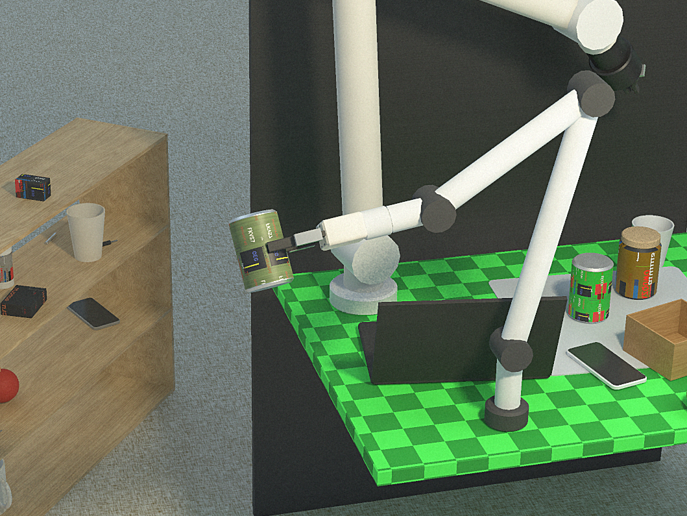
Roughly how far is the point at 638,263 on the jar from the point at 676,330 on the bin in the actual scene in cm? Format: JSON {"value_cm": 16}
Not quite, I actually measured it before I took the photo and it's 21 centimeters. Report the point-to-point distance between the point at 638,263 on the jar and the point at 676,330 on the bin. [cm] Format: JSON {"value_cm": 21}
